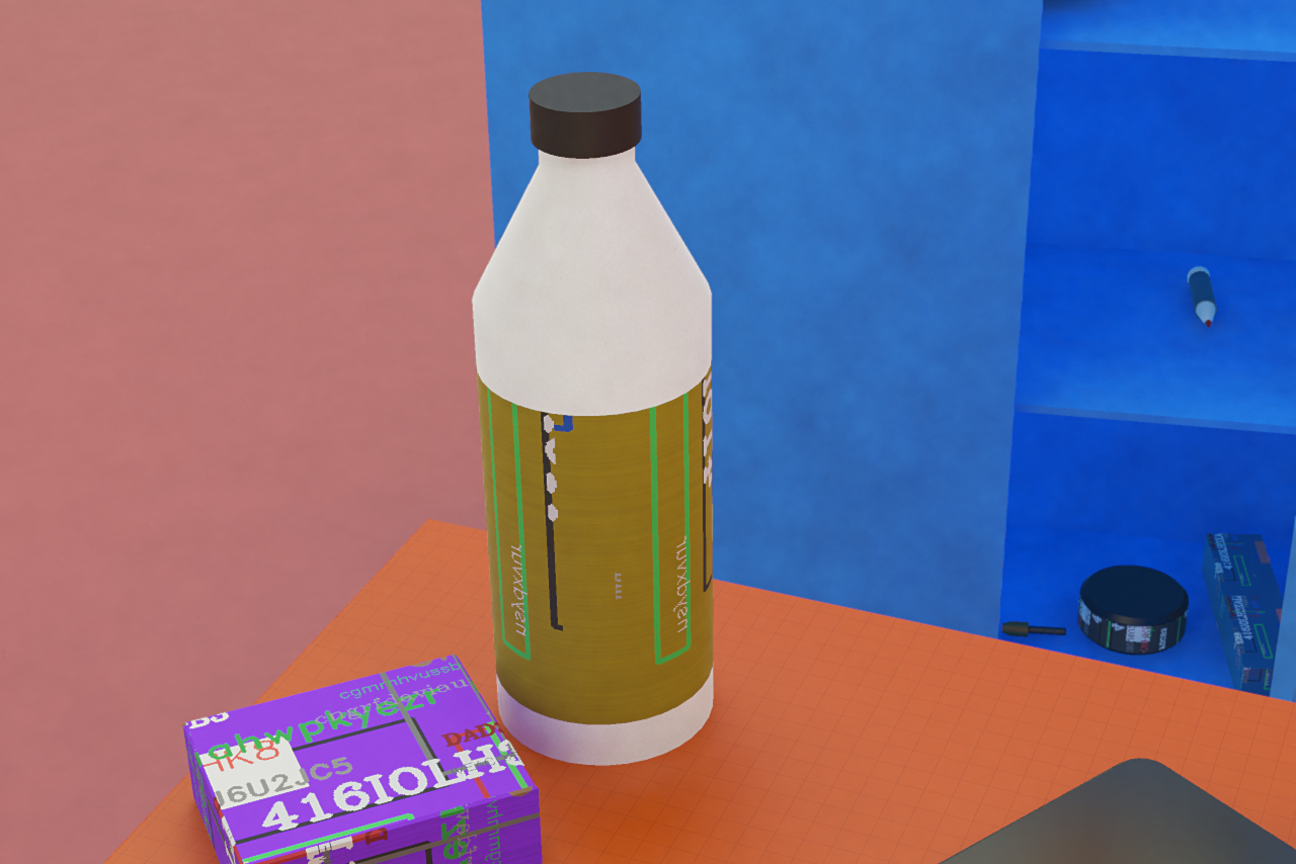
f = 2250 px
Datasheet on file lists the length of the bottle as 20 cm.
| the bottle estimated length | 20 cm. |
